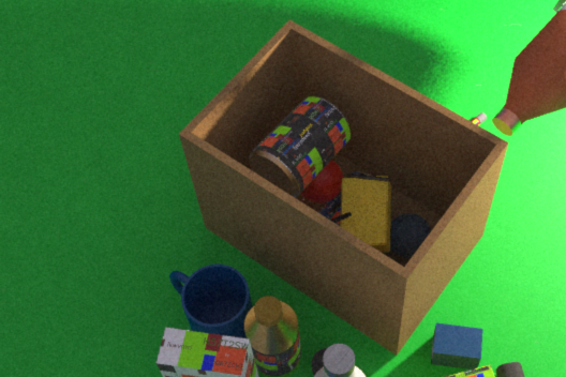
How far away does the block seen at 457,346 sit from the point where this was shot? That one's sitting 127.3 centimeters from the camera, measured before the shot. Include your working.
Distance = 127.3 cm (your figure)
No estimate is needed, so the answer is 127.3 cm.
